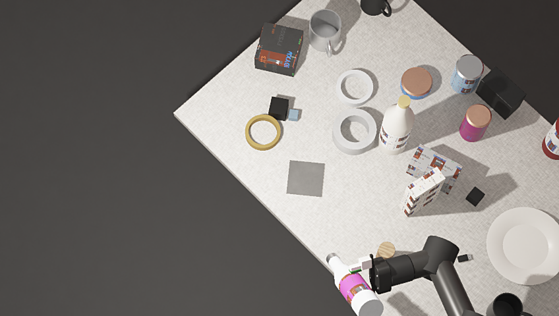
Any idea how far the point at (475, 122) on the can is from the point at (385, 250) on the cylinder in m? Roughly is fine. Around 0.4 metres.
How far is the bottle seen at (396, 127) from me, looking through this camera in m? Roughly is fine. Around 2.7 metres.
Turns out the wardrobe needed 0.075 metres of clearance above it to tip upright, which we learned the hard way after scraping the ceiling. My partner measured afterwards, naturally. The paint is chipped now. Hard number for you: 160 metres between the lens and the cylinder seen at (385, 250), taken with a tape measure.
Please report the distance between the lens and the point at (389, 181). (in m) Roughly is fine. 2.9 metres from the camera.
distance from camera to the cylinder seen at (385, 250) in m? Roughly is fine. I think there's been a mix-up: it looks like 2.7 metres, not 160 metres.
